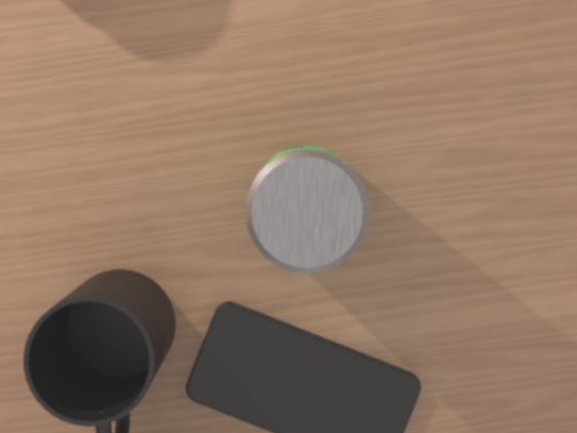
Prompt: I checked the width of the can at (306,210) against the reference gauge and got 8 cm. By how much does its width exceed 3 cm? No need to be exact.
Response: 5 cm

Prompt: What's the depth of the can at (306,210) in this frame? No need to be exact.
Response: 66 cm

